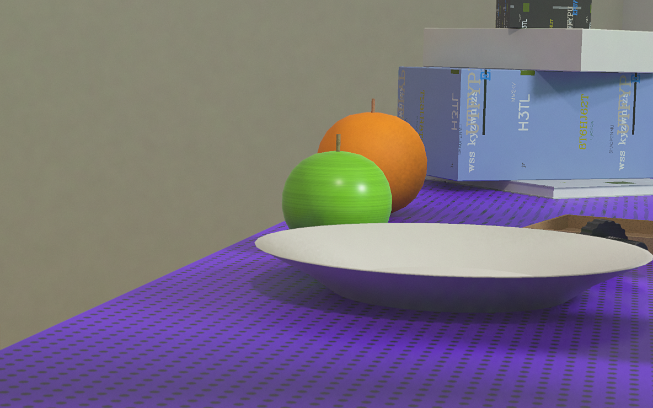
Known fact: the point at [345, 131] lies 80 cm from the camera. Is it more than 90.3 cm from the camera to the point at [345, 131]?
no
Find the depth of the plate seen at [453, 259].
61.1 cm
